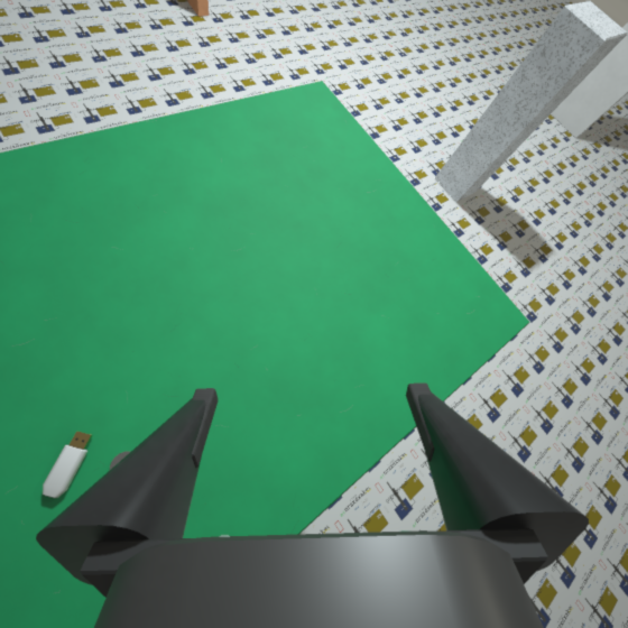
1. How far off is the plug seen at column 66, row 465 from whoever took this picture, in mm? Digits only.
257
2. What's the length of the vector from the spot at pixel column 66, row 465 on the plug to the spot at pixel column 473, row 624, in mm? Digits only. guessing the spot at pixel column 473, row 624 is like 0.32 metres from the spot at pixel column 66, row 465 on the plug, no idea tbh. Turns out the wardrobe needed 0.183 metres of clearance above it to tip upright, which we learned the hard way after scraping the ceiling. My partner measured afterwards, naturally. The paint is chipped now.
318
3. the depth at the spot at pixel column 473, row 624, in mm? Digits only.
46
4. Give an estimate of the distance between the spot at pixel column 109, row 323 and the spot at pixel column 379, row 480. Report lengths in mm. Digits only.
893
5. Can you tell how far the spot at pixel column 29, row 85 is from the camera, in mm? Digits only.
1181
